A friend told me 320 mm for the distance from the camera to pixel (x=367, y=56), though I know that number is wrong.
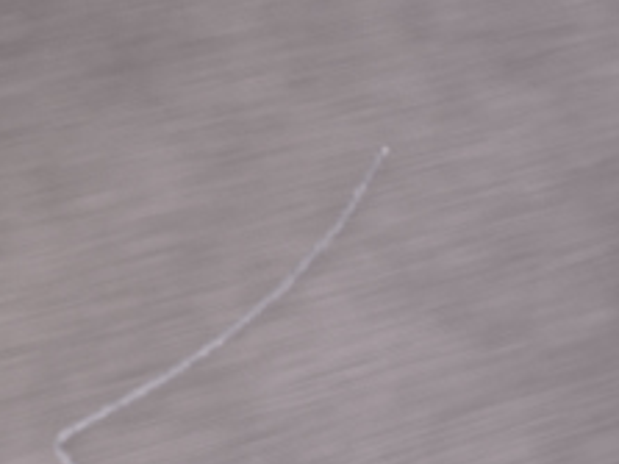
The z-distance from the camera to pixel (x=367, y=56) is 425 mm.
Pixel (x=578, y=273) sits 389 mm from the camera.
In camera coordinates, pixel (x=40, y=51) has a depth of 417 mm.
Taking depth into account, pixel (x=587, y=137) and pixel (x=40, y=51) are 223 mm apart.
